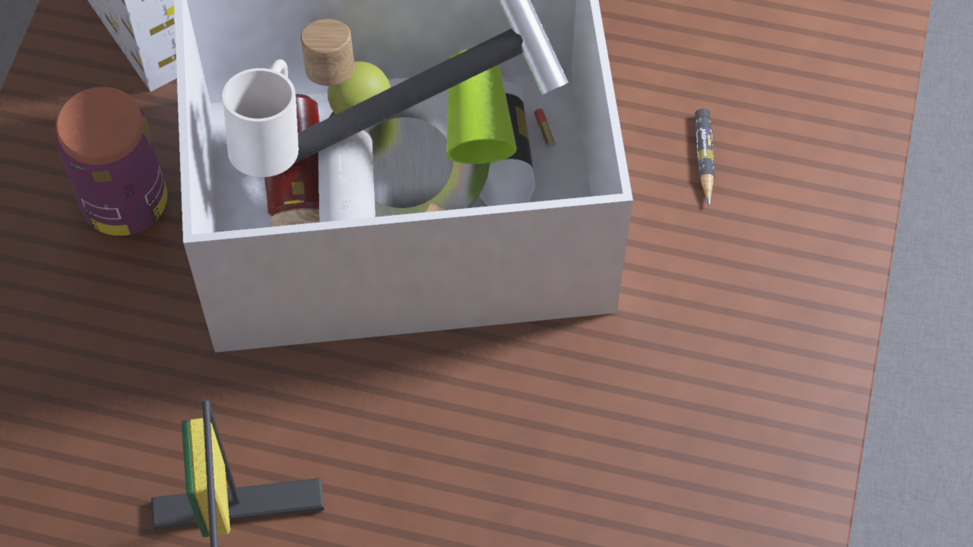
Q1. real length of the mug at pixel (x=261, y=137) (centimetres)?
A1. 10 cm

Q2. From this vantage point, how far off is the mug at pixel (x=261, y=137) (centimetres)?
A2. 171 cm

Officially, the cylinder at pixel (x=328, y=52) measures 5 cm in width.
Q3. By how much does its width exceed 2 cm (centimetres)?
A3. 3 cm

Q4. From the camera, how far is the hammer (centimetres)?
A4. 181 cm

